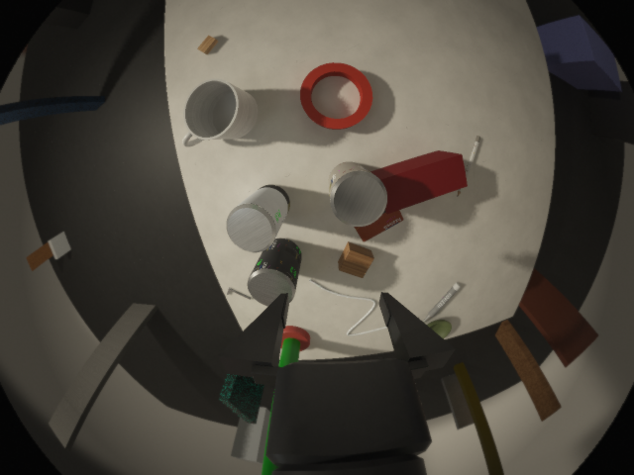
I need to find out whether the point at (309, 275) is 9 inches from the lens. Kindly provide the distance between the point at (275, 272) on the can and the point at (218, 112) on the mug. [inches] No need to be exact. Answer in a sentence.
Measured point to point, the point at (275, 272) on the can and the point at (218, 112) on the mug are 11 inches apart.
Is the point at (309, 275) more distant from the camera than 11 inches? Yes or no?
yes
